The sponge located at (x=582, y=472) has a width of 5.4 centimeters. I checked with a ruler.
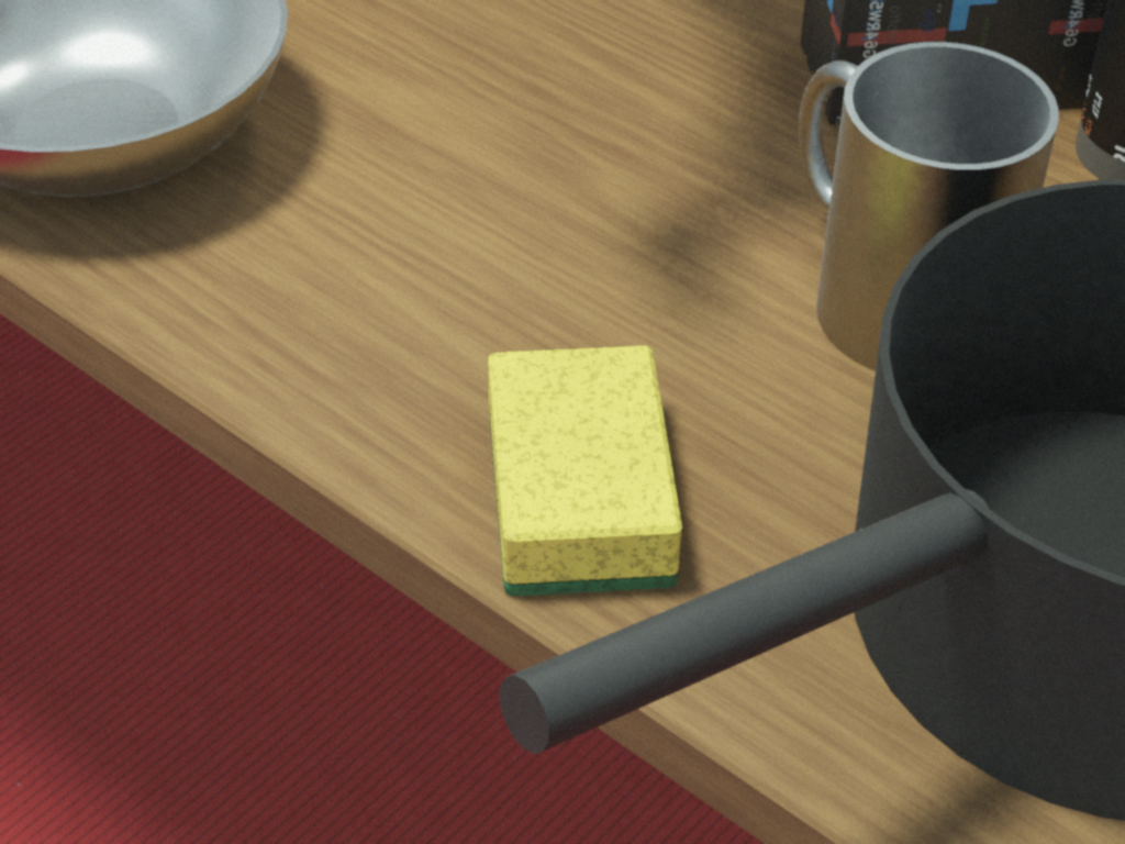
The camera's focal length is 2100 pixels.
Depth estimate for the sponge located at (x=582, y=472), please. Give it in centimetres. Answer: 63.7 centimeters.
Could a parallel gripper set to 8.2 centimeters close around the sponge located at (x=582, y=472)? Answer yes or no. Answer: Yes
